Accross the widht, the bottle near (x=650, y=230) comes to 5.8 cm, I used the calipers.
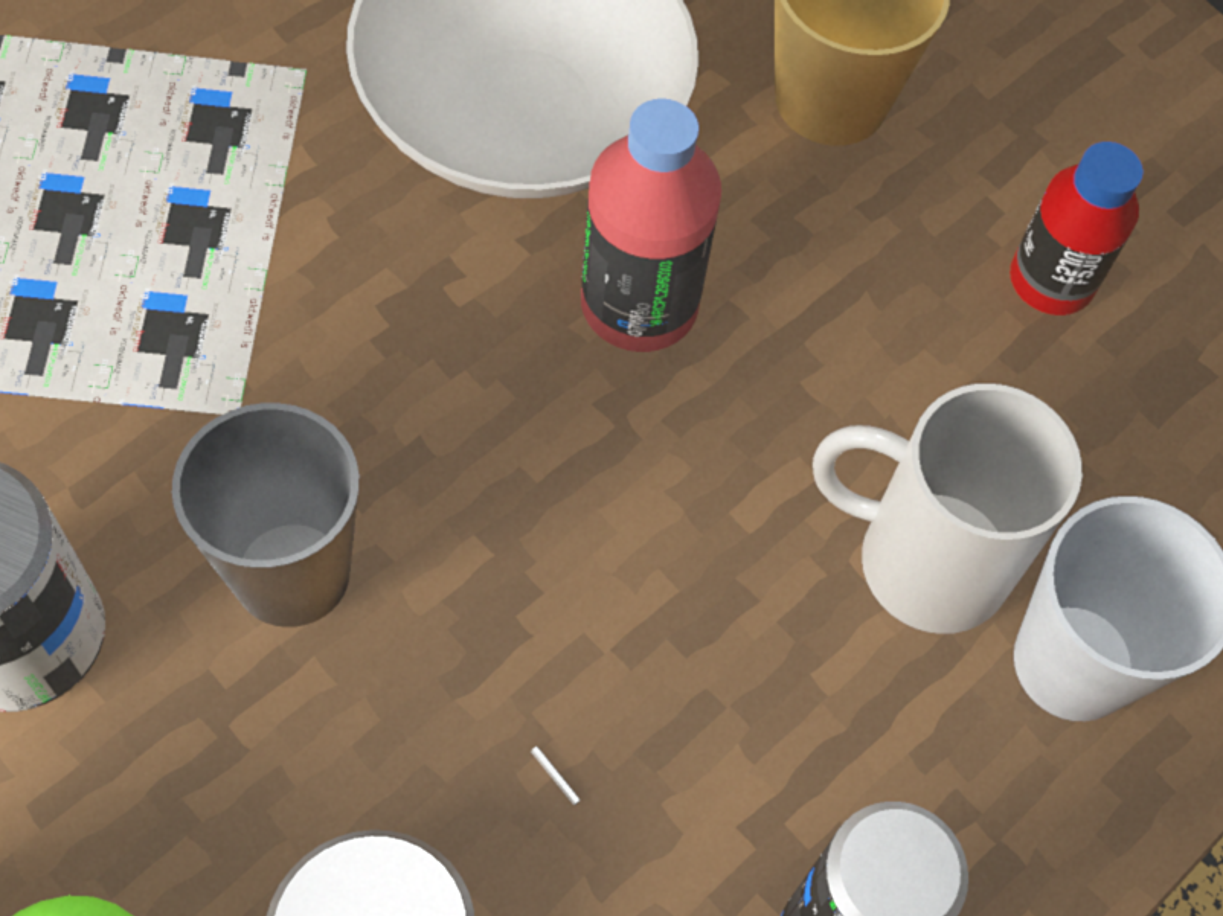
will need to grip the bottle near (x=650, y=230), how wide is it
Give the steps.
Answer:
True size = 5.8 cm (given)
There's nothing to calculate: the width is 5.8 cm.
